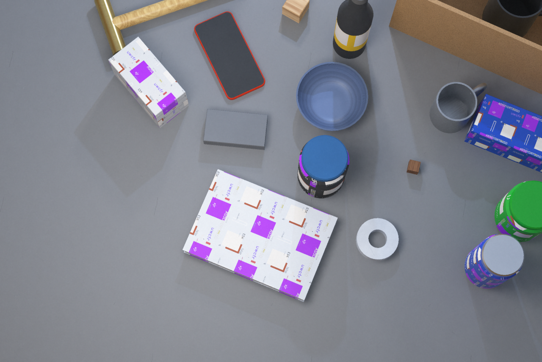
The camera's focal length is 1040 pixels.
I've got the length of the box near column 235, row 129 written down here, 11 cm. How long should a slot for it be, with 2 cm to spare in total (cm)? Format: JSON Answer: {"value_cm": 13}
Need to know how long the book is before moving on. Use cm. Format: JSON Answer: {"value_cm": 23}
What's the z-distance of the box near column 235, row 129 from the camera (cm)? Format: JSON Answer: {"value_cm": 187}
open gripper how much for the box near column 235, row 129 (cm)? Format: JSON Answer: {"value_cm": 6}
